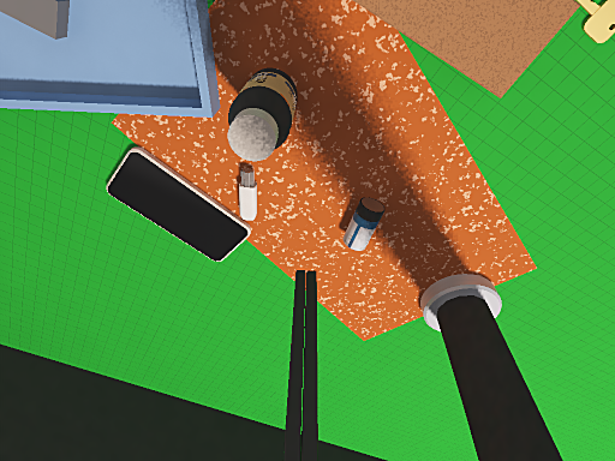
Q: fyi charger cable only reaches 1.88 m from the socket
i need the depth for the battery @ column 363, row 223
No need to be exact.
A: 0.33 m.
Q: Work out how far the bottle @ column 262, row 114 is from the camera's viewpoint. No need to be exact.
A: 0.21 m.
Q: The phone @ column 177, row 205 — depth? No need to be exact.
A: 0.35 m.
